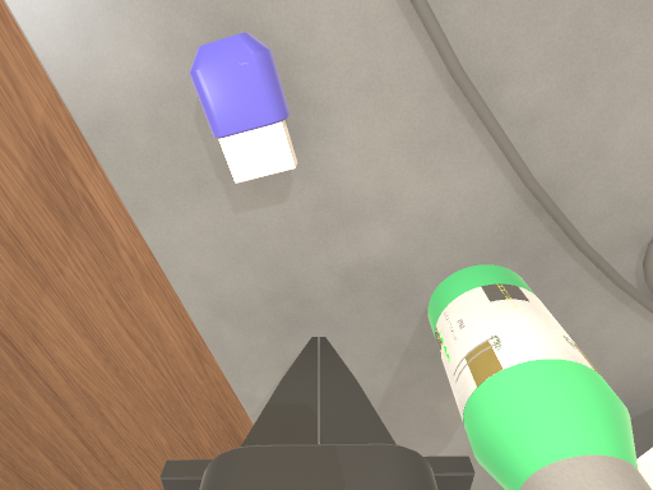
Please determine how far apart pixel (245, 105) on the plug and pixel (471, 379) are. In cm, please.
approximately 11.1 cm

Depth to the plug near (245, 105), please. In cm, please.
approximately 11.6 cm

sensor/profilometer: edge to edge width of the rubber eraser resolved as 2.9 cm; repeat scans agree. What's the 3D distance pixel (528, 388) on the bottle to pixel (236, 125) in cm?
approximately 11.5 cm

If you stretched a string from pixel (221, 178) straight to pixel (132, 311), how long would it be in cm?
approximately 95.8 cm

